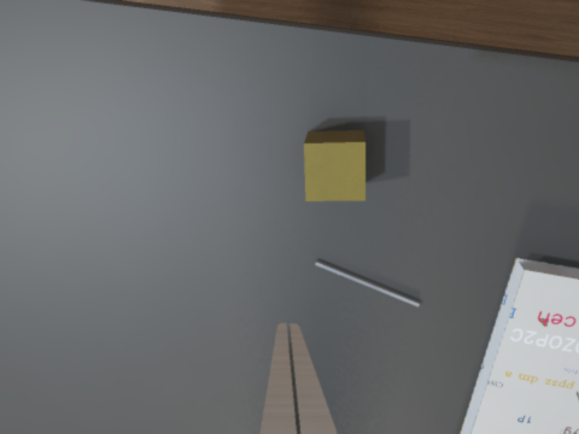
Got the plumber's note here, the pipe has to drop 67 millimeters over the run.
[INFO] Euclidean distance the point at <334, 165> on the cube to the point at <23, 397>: 300 millimeters
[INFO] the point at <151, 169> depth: 351 millimeters
